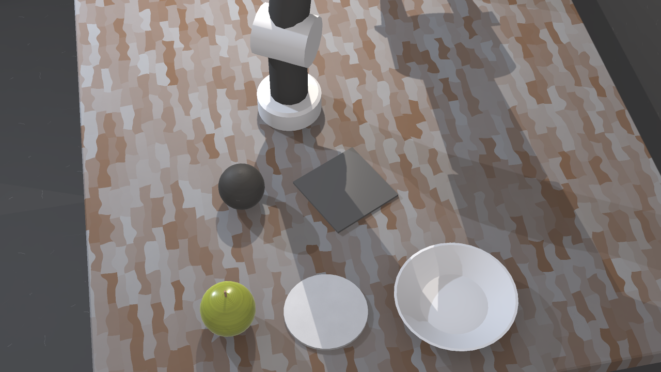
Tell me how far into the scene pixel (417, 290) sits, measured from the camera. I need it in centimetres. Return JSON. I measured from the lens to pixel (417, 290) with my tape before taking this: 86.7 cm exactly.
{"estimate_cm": 86.7}
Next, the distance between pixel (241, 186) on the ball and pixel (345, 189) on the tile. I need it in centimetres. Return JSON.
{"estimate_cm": 11}
